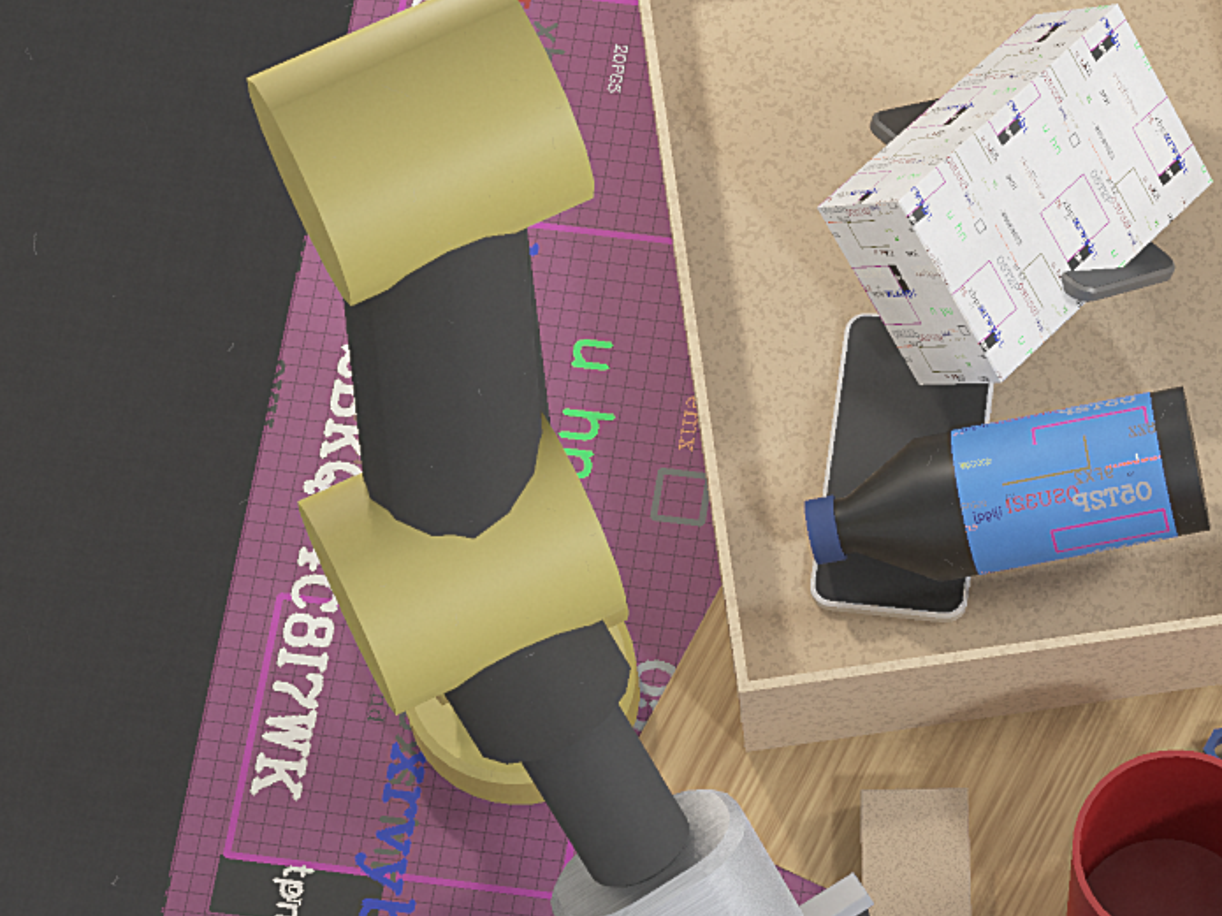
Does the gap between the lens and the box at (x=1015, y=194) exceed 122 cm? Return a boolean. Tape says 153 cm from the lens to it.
true
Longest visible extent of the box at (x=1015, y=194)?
13 cm
